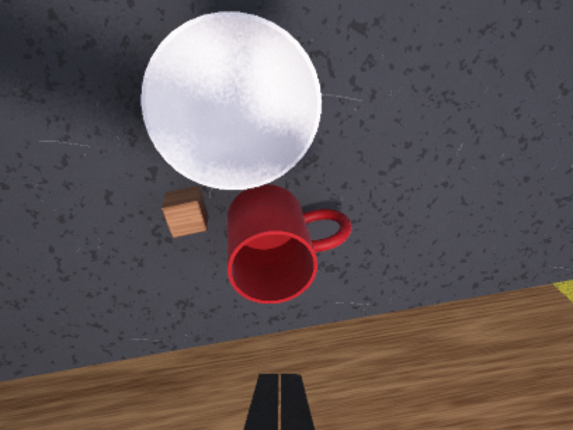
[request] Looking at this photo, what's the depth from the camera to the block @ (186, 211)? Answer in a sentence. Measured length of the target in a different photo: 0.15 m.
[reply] The camera is 0.364 m from the block @ (186, 211).
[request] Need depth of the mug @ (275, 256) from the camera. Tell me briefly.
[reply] 0.413 m or so.
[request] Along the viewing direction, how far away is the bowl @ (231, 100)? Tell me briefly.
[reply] Maybe 0.349 m.
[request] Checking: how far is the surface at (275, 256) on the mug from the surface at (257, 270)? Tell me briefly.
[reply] Somewhere around 0.028 m.
